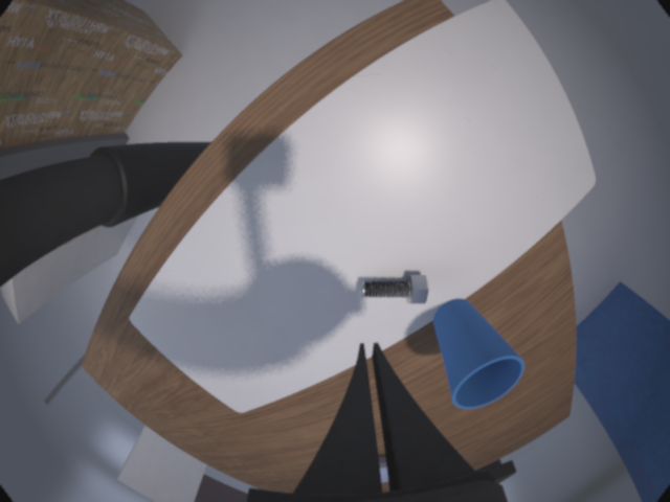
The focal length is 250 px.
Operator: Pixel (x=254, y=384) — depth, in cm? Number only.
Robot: 29.7
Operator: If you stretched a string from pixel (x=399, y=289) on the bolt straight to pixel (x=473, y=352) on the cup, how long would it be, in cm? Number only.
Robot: 8.3
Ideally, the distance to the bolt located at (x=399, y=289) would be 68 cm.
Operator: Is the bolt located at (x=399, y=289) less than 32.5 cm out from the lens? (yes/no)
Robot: yes
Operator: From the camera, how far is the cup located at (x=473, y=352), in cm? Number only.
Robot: 15.9
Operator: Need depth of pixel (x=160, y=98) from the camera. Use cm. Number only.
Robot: 82.1
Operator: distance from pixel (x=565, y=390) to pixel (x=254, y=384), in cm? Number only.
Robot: 61.1
